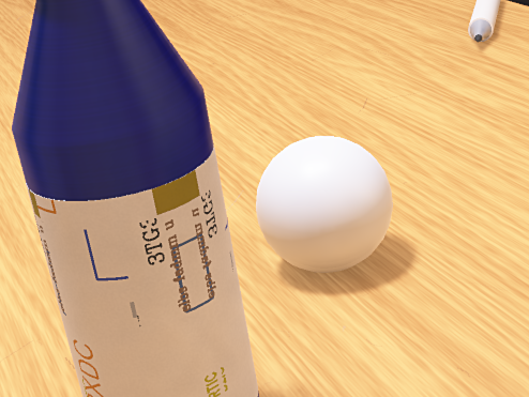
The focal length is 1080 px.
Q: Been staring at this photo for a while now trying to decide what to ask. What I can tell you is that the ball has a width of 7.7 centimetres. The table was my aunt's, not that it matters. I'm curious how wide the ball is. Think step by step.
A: Real span: about 7.7 cm (from the question)
Answer: 7.7 cm
